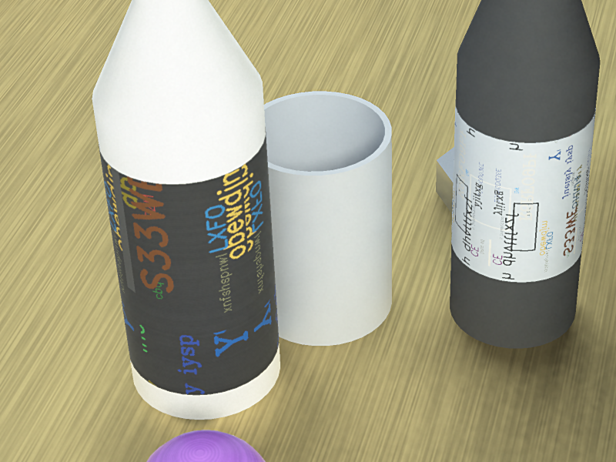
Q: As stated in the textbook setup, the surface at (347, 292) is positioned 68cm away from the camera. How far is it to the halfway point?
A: 34cm
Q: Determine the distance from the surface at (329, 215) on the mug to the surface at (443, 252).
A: 11.5cm
